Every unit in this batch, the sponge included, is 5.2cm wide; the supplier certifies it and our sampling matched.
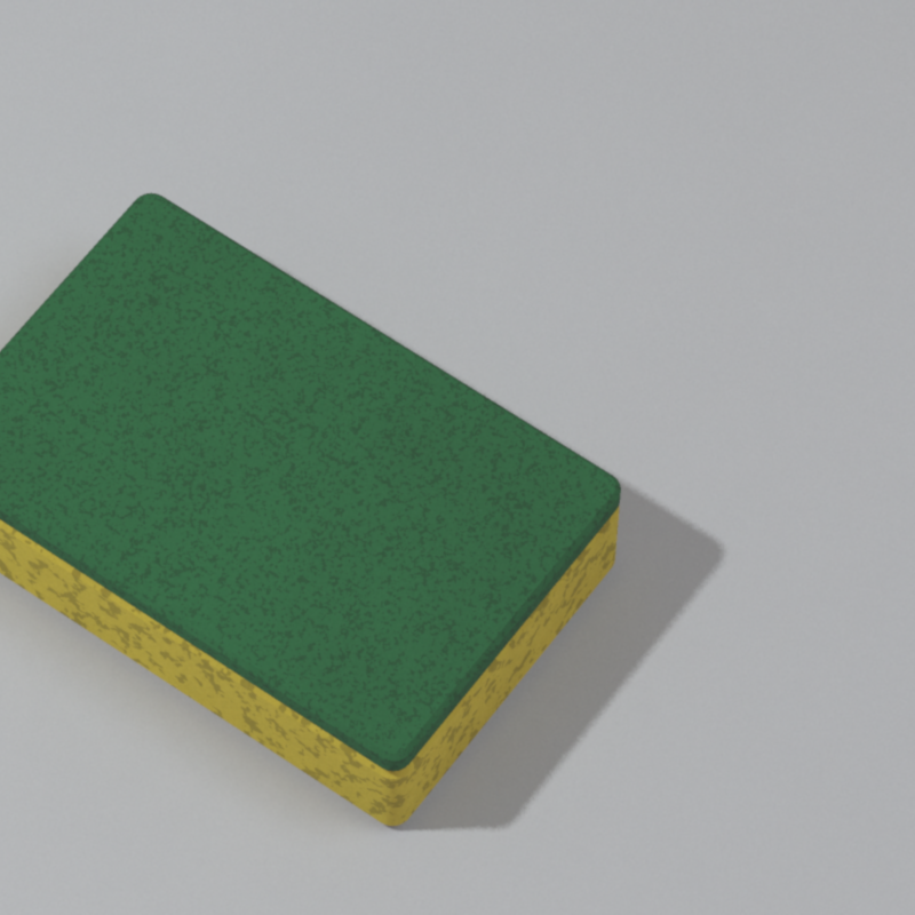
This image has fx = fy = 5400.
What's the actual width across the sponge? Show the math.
True size ≈ 5.2 cm (your figure)
So the width is 5.2 cm.
